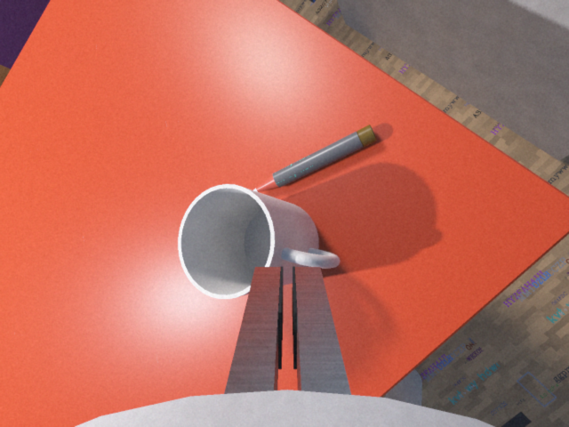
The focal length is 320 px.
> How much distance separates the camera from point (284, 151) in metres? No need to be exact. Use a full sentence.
The distance between the lens and point (284, 151) is 0.36 meters.
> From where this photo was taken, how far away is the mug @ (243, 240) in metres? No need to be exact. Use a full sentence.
The depth at the mug @ (243, 240) is 0.37 meters.
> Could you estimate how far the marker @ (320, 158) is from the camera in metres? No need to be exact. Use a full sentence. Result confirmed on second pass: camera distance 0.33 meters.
The camera is separated from the marker @ (320, 158) by 0.33 meters.
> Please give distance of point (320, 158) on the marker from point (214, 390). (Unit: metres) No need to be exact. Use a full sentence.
A straight line from point (320, 158) on the marker to point (214, 390) would be 0.29 meters long.
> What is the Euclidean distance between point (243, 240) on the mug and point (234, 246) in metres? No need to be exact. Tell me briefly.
Straight-line distance, point (243, 240) on the mug to point (234, 246): 0.02 meters.
